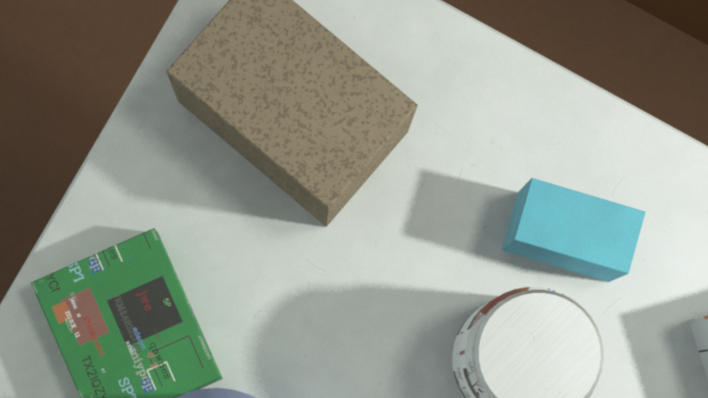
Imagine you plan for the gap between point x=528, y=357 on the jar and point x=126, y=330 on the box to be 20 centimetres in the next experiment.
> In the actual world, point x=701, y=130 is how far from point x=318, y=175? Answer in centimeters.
104.2
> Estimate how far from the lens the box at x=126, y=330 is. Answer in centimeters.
86.8
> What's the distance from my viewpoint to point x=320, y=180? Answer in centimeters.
82.5
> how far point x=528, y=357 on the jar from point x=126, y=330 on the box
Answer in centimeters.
22.4
